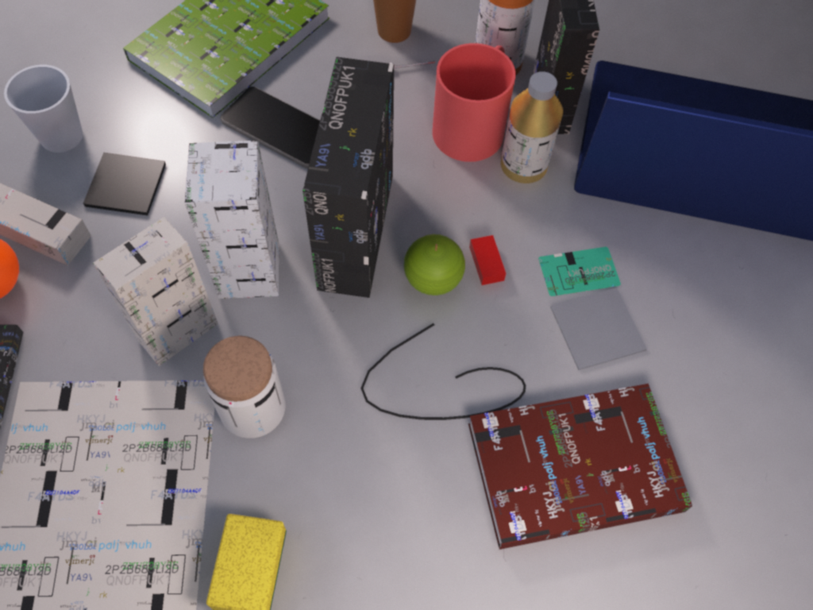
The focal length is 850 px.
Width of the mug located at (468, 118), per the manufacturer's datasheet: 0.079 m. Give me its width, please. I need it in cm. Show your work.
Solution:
Real span = 7.9 cm (from the question)
No estimate is needed, so the answer is 7.9 cm.
